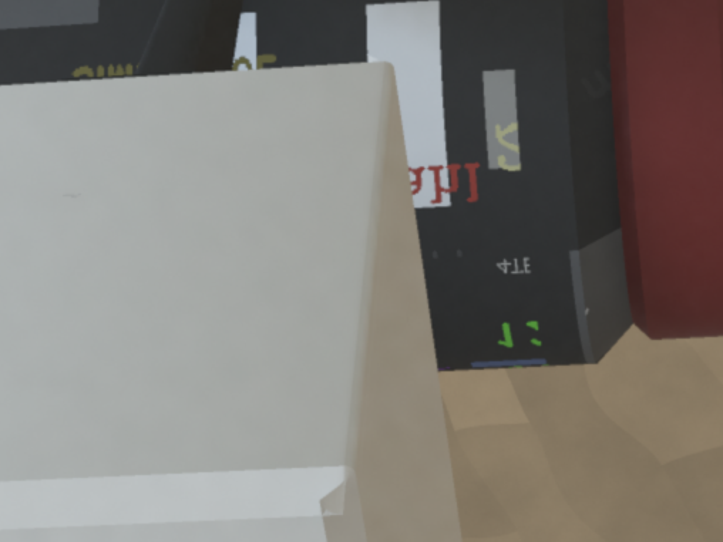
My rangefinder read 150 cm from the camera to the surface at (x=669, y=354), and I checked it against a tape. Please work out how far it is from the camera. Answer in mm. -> 1500 millimetres
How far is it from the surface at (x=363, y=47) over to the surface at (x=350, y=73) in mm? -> 61 millimetres
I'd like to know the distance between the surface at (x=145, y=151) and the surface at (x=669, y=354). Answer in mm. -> 1280 millimetres
